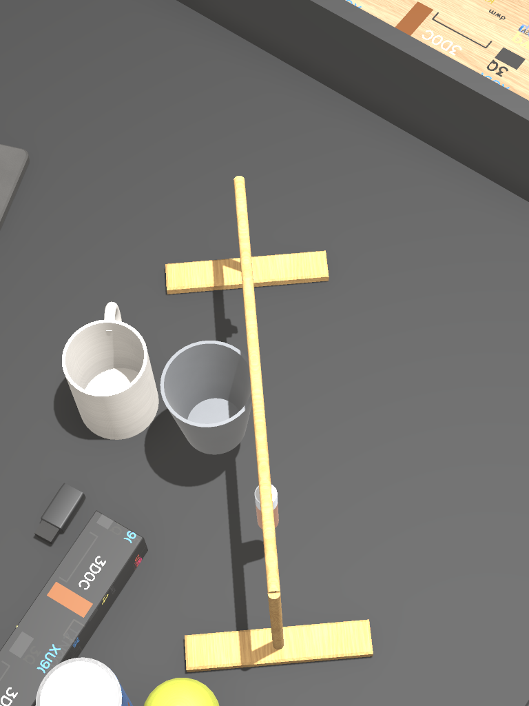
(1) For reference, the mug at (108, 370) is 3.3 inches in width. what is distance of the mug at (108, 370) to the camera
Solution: 54.8 inches.
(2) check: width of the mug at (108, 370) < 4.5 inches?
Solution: Yes.
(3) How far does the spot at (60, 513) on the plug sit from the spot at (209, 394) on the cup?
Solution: 7.6 inches.
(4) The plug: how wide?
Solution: 1.1 inches.
